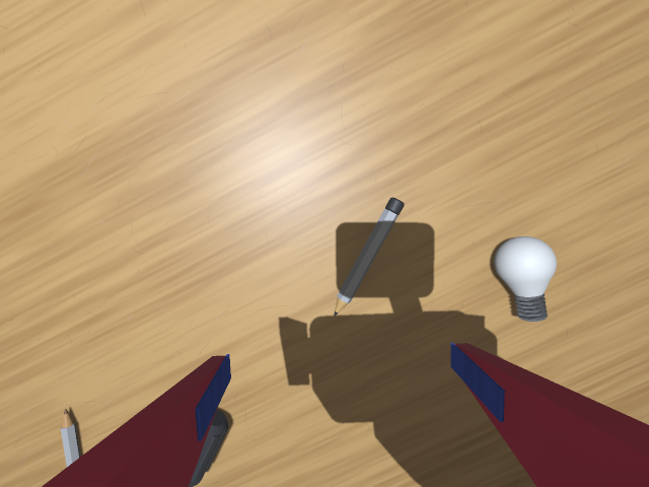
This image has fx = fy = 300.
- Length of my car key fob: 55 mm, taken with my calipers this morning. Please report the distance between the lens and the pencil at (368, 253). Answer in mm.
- 202 mm
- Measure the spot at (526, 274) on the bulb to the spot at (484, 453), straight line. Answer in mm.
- 151 mm
